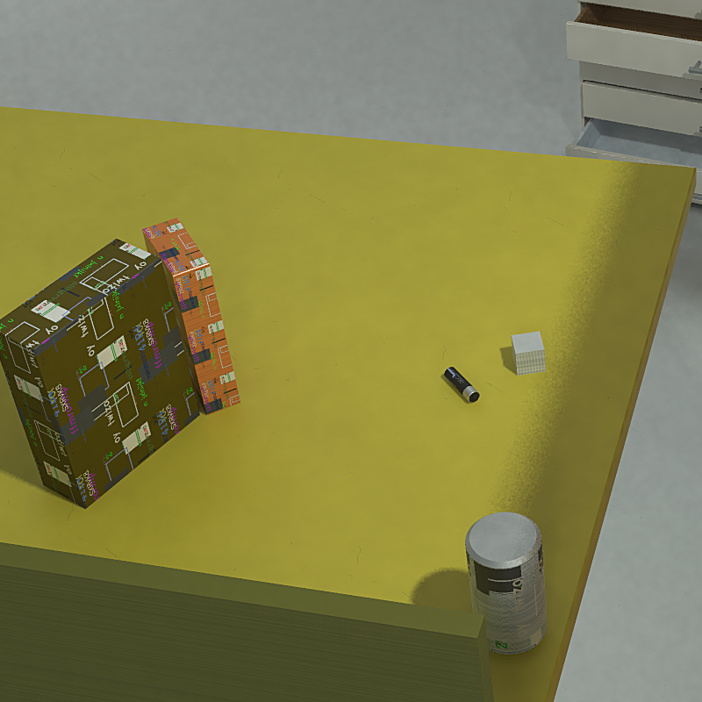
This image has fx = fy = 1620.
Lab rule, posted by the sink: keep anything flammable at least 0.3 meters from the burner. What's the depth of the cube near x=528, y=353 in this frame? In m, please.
1.72 meters
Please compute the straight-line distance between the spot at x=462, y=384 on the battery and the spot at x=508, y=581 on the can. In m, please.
0.37 meters
